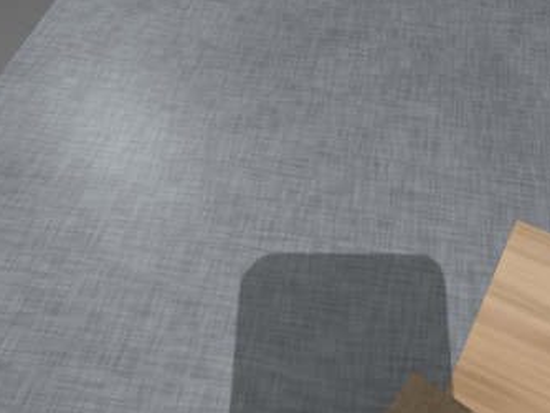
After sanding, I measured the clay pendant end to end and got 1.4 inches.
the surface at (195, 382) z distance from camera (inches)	8.1
